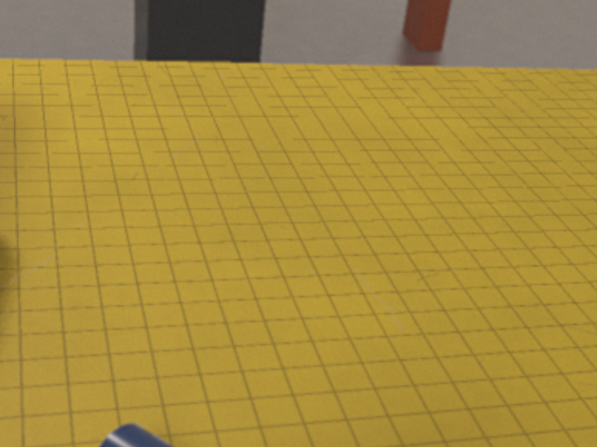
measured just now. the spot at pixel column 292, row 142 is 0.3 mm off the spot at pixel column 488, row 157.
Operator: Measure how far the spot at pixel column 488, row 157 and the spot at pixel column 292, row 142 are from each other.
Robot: That 0.3 mm doesn't fit this picture. I'd estimate 69 mm.
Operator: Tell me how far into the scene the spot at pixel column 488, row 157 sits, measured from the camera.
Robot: about 334 mm
